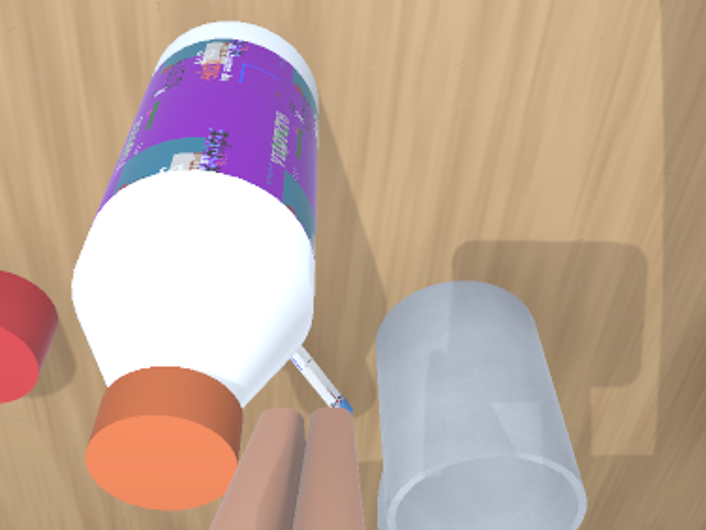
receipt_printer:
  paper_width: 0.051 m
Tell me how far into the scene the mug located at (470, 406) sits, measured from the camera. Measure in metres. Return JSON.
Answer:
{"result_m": 0.287}
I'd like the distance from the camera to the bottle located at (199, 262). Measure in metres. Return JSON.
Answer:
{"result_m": 0.177}
